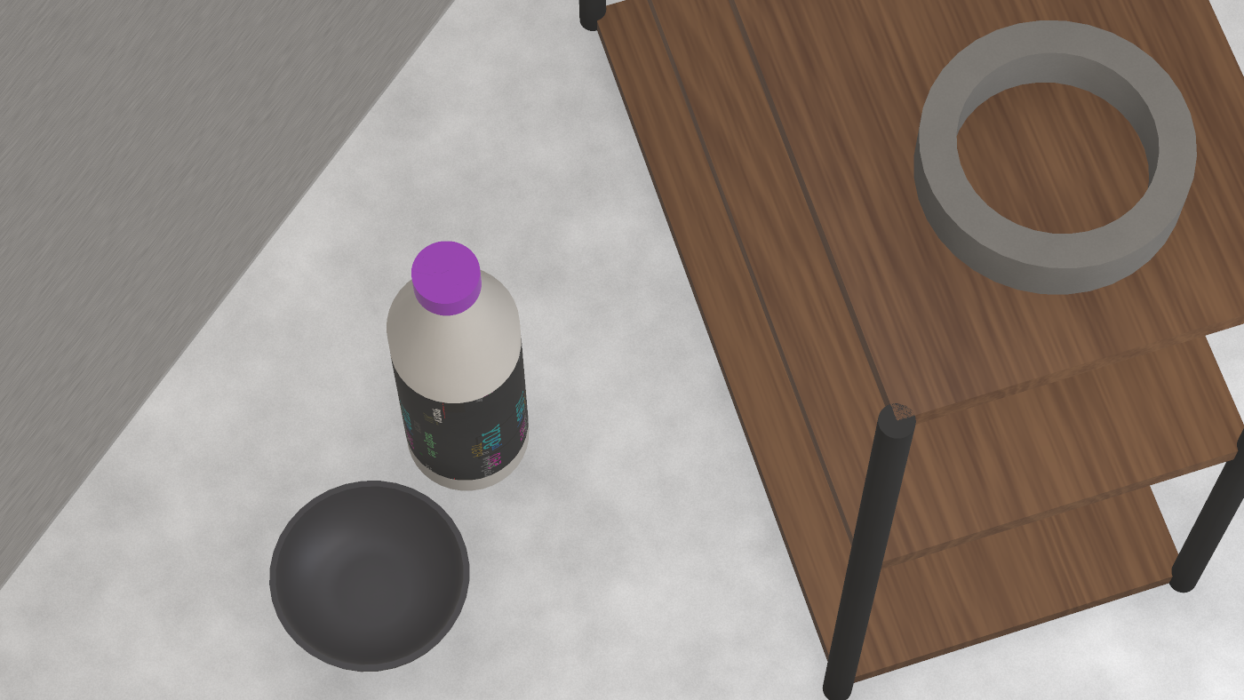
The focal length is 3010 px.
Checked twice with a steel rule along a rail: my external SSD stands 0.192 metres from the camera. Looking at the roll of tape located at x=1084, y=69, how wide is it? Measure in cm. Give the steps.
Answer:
Depth ≈ 112.9 cm
Opposite edges: (922, 111), (1184, 203)
Apparent size = √((1184 − 922)² + (203 − 111)²) = 278 px
Actual size = depth × apparent size / focal length = 112.9 × 278 / 3010 = 10.4 cm
